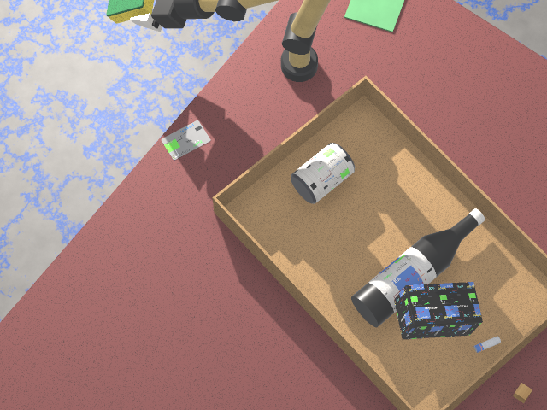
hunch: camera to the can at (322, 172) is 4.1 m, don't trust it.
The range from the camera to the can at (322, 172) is 3.12 m.
